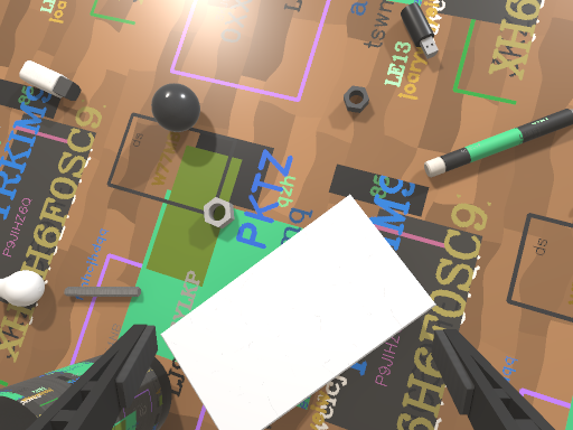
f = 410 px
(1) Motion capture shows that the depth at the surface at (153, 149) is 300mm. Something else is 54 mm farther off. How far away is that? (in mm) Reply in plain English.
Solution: That would be 354 mm.
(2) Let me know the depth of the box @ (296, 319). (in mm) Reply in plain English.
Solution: That's 183 mm.
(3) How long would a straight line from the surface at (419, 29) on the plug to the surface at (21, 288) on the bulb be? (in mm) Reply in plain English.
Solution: I get 318 mm.
